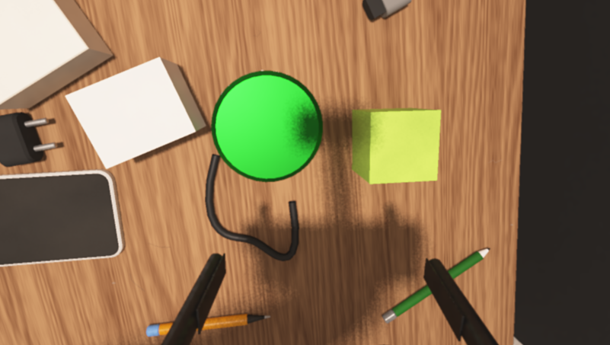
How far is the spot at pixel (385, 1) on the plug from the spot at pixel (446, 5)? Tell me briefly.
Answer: 62mm or so.
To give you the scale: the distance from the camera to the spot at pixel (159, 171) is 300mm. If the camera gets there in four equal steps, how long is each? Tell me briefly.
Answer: It works out to 75mm.
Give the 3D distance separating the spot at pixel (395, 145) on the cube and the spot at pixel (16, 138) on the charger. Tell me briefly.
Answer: It comes to 282mm.
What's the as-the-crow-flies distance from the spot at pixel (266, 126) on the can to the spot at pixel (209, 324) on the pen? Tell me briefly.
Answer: It comes to 194mm.
